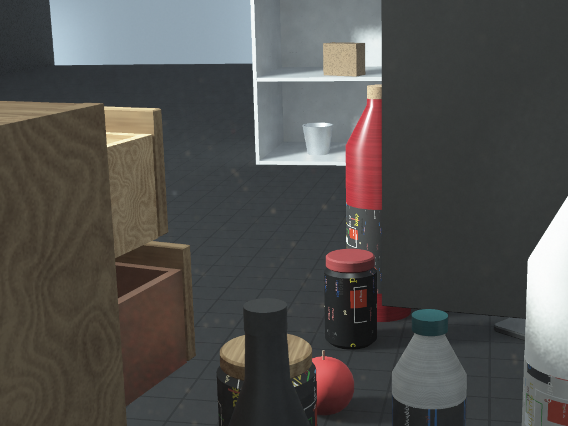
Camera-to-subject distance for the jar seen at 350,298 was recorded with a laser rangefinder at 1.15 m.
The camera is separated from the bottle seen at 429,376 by 0.77 m.
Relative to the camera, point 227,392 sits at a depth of 0.77 m.
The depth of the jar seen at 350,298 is 1.15 m.
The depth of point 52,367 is 0.59 m.
